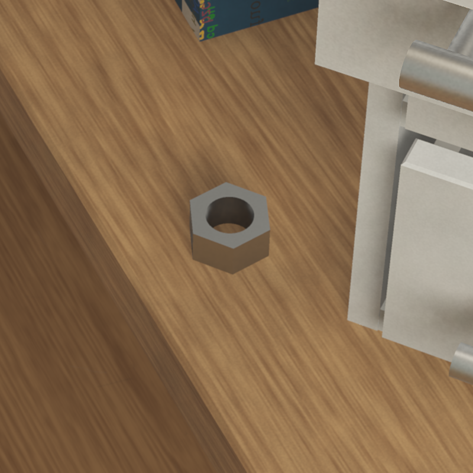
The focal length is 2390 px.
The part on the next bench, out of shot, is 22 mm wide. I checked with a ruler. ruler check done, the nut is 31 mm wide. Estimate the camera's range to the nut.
It's 946 mm away.
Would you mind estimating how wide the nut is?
According to the information above, 31 mm.
